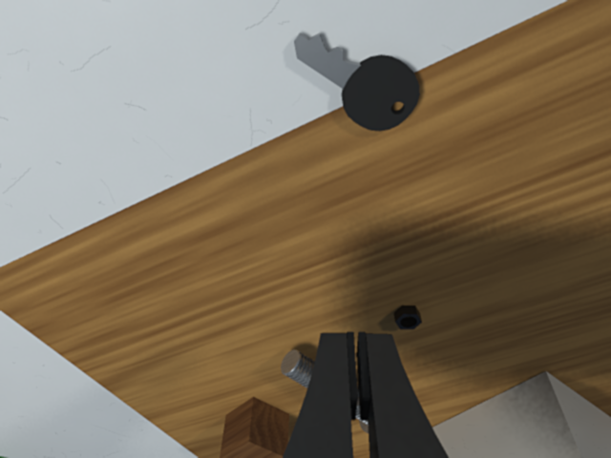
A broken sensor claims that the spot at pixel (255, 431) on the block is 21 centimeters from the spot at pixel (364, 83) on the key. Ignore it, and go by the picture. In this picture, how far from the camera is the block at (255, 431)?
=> 24 centimeters
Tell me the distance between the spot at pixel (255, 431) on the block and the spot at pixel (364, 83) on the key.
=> 17.2 centimeters
